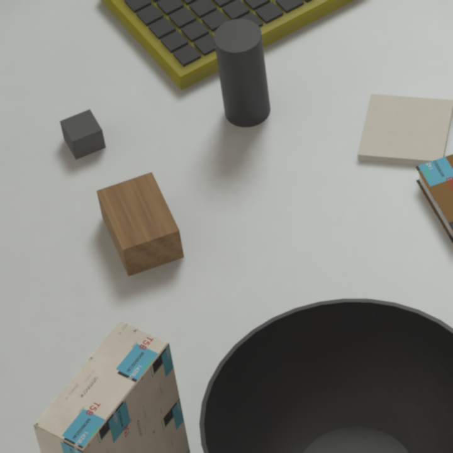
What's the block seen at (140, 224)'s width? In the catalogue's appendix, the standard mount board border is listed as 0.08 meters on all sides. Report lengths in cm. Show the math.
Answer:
Distance ~ 156.4 cm
Opposite edges: (109, 234), (171, 213)
Apparent span = sqrt((171 - 109)**2 + (234 - 213)**2) = 65 px
Focal length ~ 2170 px
Physical span = distance * apparent span / focal length = 156.4 * 65 / 2170 = 4.7 cm
